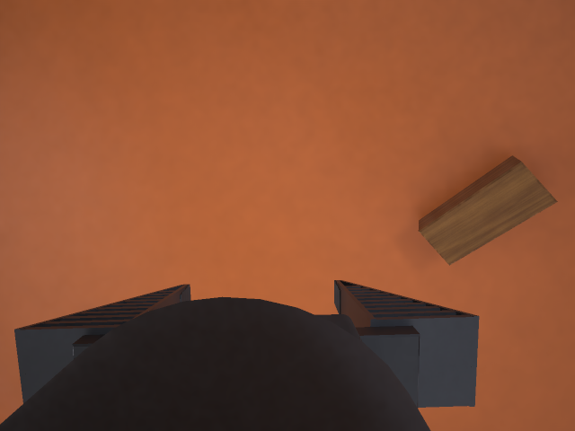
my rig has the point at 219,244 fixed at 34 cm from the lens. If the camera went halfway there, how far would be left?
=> It works out to 17 cm.
